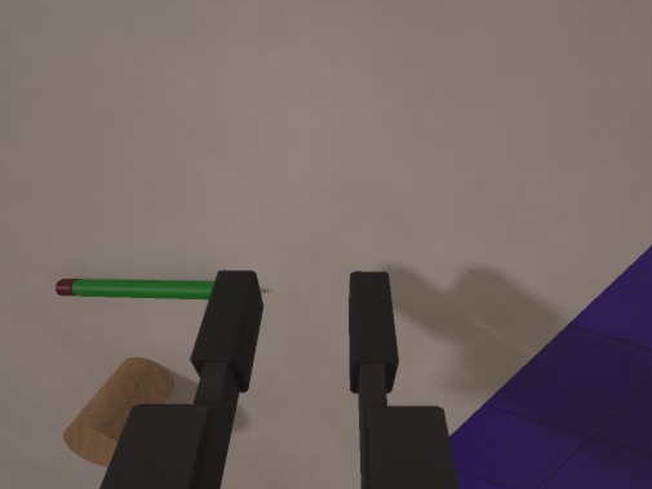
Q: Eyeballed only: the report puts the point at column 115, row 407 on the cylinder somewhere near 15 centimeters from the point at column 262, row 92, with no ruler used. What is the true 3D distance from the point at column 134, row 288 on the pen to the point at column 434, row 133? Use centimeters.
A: 13.9 centimeters
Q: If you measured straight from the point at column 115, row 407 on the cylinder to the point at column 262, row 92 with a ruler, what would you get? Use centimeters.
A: 15.8 centimeters
